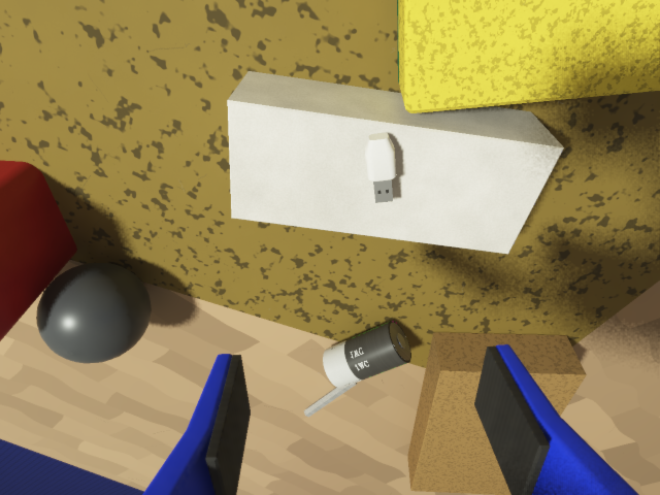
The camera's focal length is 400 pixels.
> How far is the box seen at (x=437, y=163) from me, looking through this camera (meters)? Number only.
0.181
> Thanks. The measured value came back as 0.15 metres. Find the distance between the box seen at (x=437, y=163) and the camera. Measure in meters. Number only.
0.15
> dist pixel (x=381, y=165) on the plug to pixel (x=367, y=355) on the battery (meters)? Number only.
0.141
